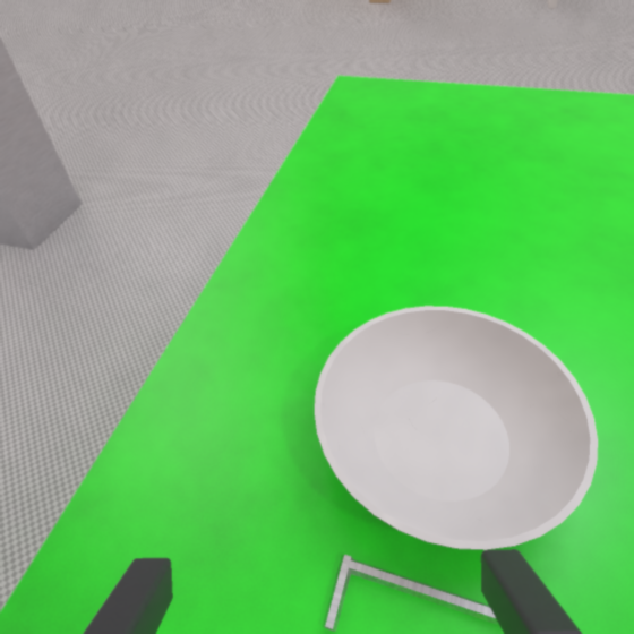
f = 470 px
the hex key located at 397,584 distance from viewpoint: 20.2 cm.
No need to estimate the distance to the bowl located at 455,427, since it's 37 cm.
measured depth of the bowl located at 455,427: 37 cm.
